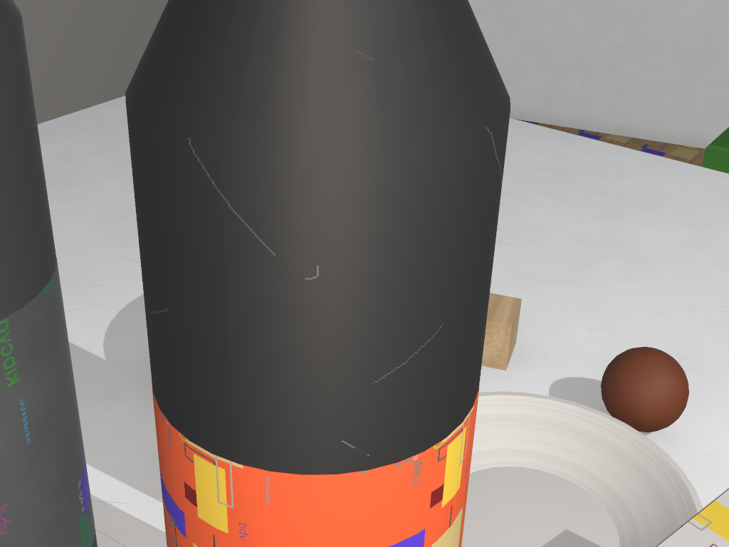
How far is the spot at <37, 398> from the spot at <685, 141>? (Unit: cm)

around 264.5 centimetres

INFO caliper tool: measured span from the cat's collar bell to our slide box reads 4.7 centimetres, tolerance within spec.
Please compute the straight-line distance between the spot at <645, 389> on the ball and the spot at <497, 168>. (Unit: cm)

around 28.4 centimetres

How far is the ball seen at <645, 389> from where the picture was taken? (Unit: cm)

around 46.1 centimetres

